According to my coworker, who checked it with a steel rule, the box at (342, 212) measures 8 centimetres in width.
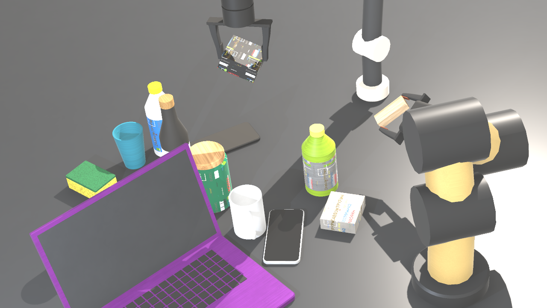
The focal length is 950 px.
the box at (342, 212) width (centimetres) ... 8
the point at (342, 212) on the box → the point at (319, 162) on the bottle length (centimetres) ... 12
